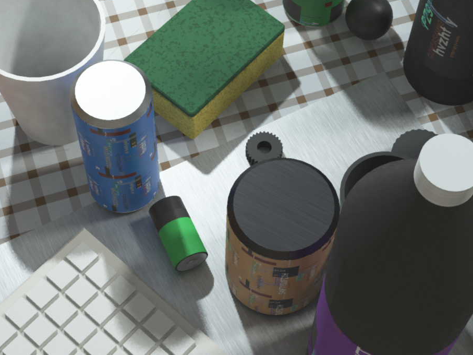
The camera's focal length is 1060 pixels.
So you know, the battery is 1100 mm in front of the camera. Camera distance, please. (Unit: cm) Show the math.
Depth = 110.0 cm (from the question)
Answer: 110.0 cm
